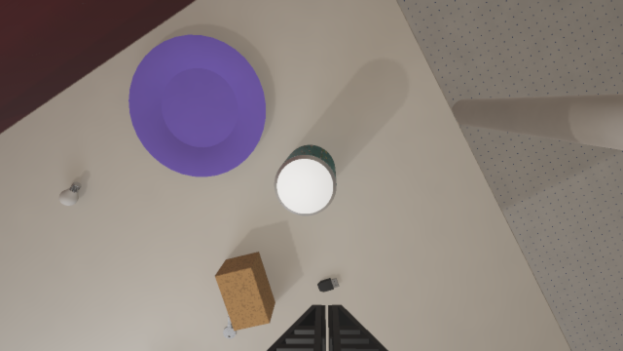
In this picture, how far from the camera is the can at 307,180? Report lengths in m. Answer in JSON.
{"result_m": 0.404}

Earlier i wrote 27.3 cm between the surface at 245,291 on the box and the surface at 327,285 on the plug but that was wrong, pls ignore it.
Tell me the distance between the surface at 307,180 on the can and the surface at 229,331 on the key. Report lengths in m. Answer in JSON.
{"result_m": 0.328}

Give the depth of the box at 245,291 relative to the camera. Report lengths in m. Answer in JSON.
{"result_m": 0.498}

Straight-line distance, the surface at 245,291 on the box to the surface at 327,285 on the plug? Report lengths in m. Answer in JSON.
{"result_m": 0.127}

